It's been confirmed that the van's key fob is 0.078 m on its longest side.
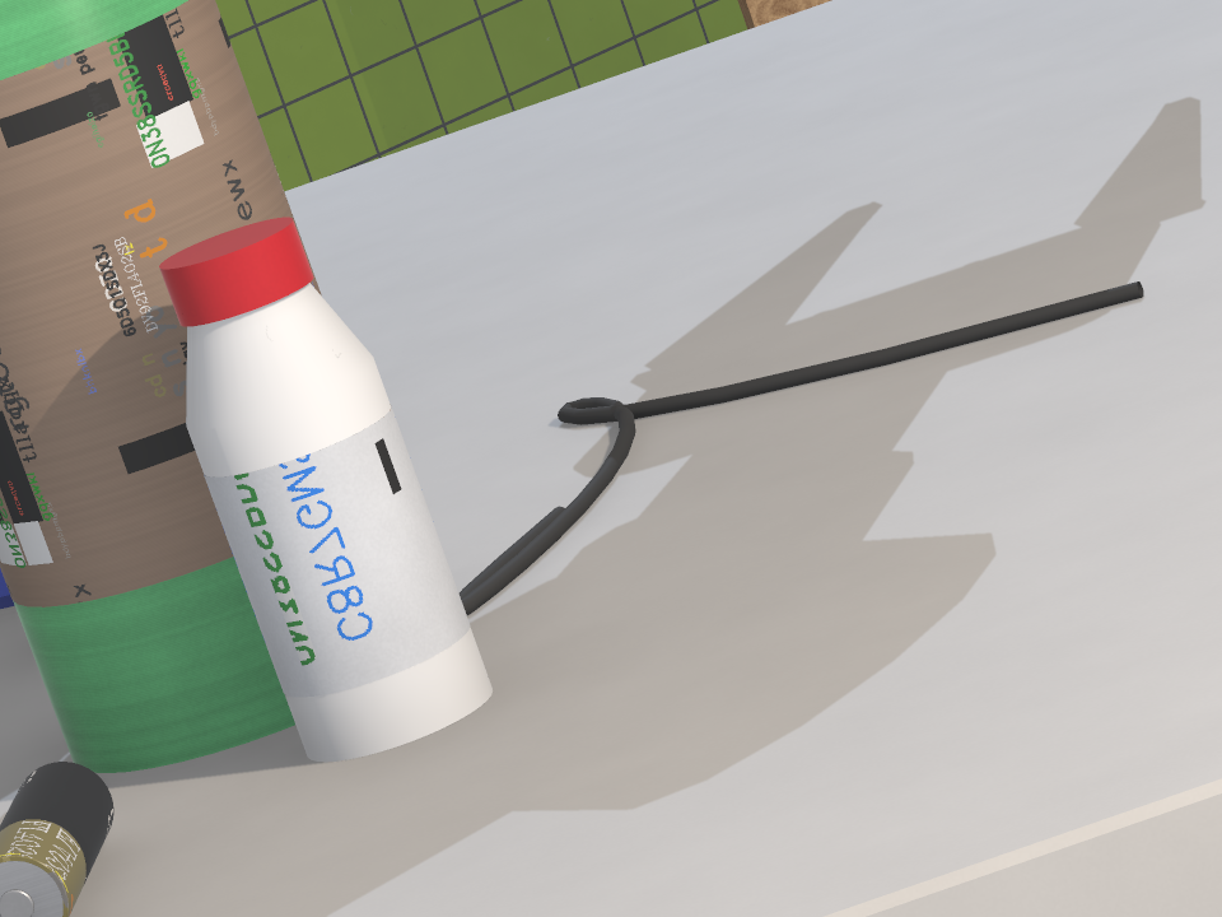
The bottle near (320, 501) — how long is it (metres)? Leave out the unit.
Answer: 0.11
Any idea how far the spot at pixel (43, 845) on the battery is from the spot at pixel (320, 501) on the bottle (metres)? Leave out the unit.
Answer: 0.1
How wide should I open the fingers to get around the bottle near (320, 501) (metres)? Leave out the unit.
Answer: 0.04
